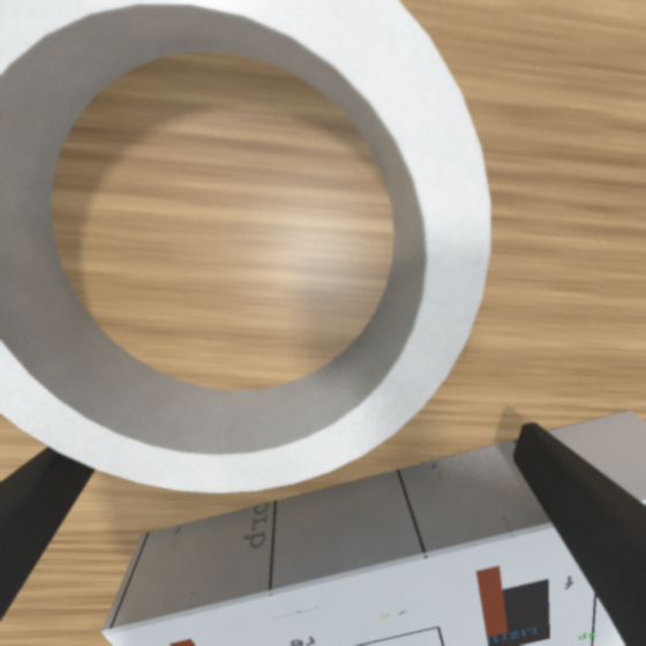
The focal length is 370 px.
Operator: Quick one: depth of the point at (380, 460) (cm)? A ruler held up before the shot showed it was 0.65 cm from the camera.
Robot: I think there's been a mix-up: it looks like 11.4 cm, not 0.65 cm.
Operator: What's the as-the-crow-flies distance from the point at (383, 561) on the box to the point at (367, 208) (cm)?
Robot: ~8.5 cm
